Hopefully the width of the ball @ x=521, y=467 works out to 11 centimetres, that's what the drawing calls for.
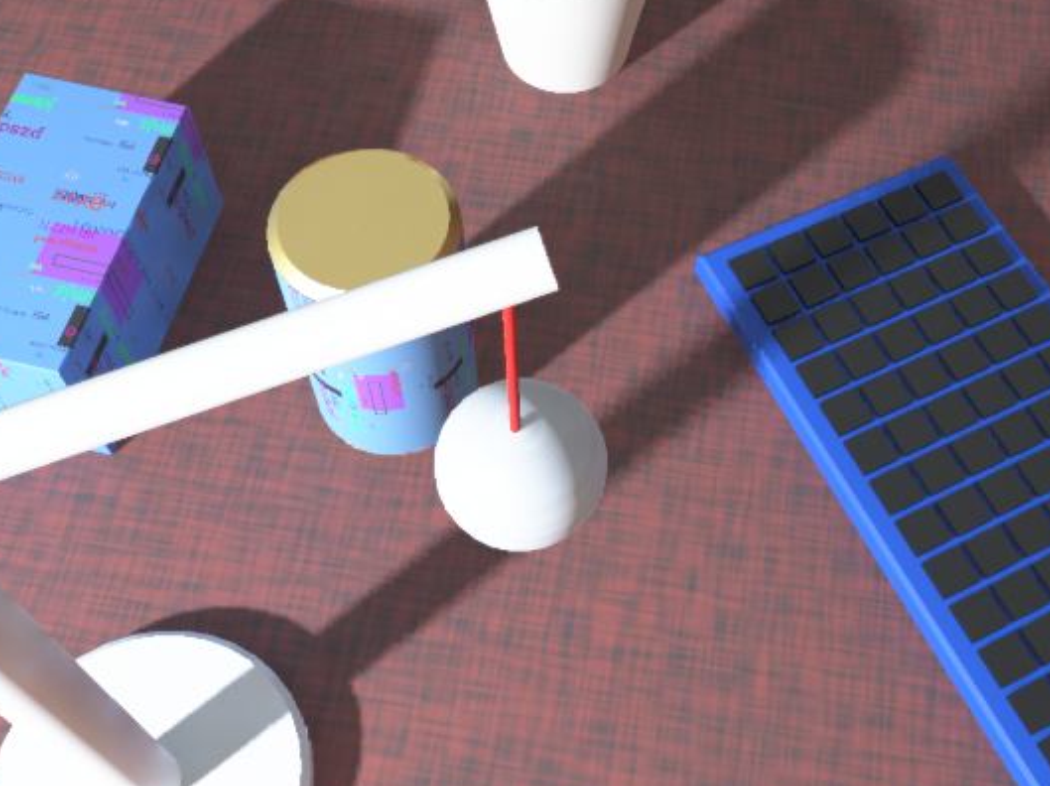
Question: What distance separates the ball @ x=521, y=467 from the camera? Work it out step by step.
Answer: Actual size ≈ 4.1 cm
Edges: (435, 465), (606, 465)
Apparent size = 606 - 435 = 171 px
Focal length ≈ 1390 px
Depth = focal length × actual size / apparent size = 1390 × 4.1 / 171 = 33.3 cm
